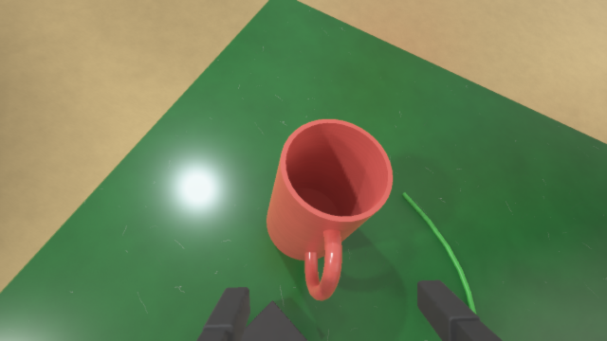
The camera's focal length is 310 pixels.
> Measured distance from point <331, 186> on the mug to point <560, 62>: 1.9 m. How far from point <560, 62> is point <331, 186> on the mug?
1.9 m
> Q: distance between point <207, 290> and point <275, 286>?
About 0.05 m
